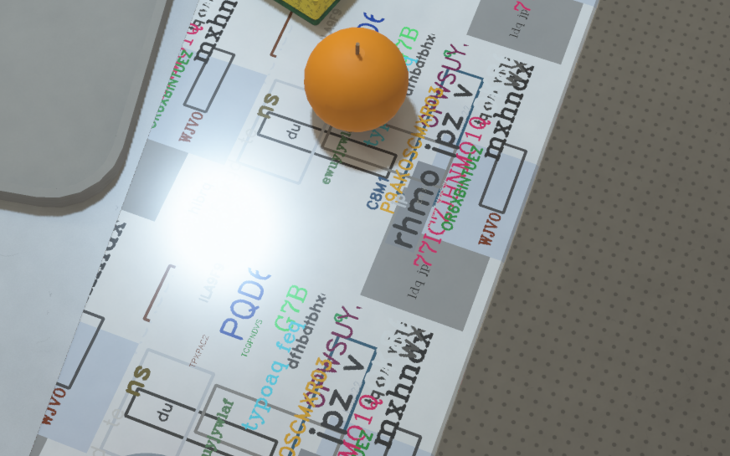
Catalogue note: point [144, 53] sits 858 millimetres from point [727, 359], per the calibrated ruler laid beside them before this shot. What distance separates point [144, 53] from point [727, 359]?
858 millimetres
